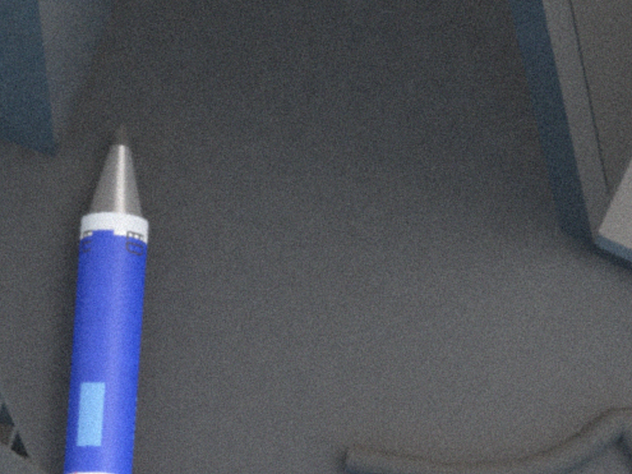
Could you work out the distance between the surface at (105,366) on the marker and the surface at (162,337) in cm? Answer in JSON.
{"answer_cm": 2.2}
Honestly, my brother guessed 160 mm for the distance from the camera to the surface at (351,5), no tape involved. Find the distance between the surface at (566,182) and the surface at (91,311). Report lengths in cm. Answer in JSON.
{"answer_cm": 11}
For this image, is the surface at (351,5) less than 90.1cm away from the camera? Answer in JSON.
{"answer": false}
